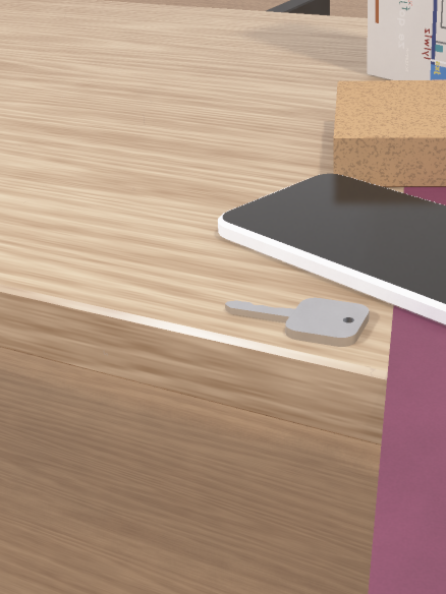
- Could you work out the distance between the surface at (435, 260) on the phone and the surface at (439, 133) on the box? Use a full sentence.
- A straight line from the surface at (435, 260) on the phone to the surface at (439, 133) on the box would be 0.102 metres long.
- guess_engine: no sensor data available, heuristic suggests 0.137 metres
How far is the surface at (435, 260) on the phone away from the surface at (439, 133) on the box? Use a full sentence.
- Taking depth into account, the surface at (435, 260) on the phone and the surface at (439, 133) on the box are 0.102 metres apart.
